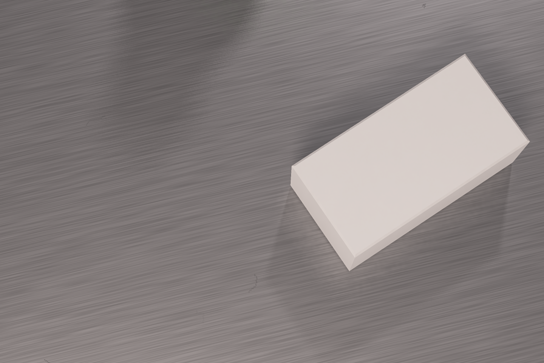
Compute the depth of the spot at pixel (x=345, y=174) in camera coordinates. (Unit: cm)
40.5 cm
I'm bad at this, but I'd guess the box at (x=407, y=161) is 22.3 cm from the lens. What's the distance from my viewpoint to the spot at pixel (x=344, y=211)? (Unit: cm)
40.2 cm
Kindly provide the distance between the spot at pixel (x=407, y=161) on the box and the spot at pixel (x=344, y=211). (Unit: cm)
2.9 cm
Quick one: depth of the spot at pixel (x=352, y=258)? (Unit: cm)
40.5 cm
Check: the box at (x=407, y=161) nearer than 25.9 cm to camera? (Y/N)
N
